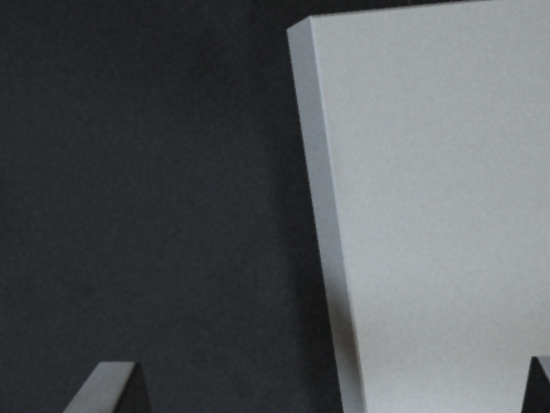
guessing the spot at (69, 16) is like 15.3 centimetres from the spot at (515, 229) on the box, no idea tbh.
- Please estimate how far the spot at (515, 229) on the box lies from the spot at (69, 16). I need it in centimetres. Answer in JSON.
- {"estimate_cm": 15.9}
